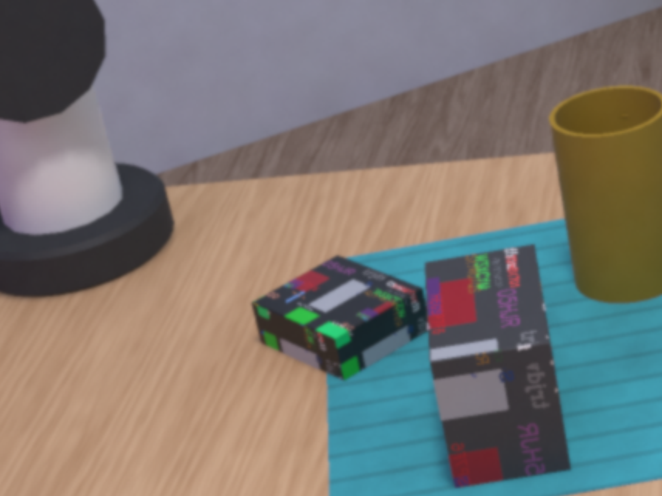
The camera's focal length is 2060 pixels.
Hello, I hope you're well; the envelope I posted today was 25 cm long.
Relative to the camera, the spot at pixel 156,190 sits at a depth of 144.8 cm.
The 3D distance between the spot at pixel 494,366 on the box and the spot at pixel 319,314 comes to 20 cm.
